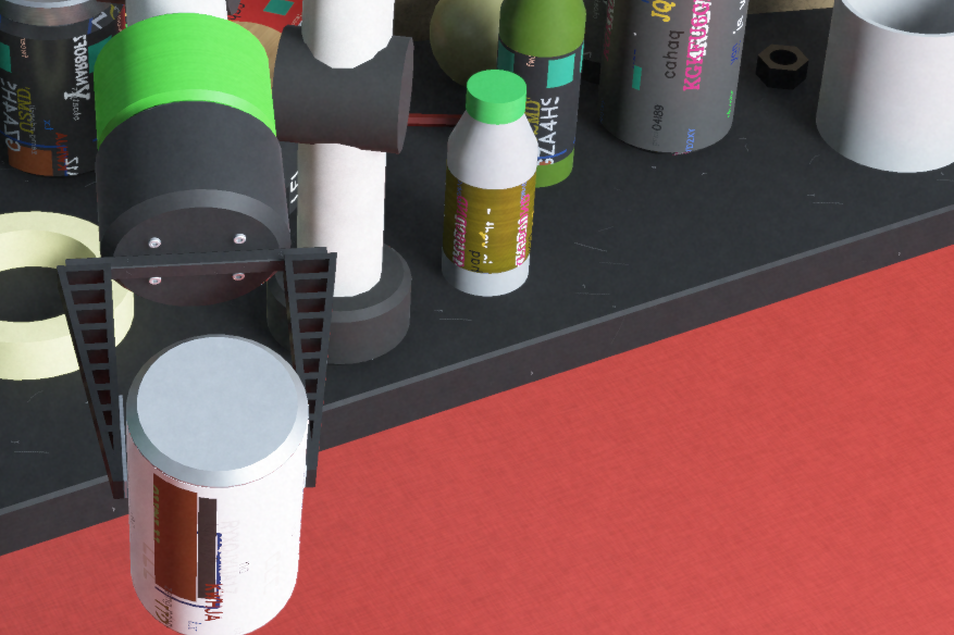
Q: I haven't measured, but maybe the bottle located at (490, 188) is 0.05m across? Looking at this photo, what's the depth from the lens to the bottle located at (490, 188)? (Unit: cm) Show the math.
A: True size ≈ 4.5 cm
Opposite edges: (446, 180), (534, 185)
Apparent size = √((534 − 446)² + (185 − 180)²) = 88 px
Focal length ≈ 2650 px
Depth = focal length × true size ÷ apparent size = 2650 × 4.5 ÷ 88 = 135.5 cm
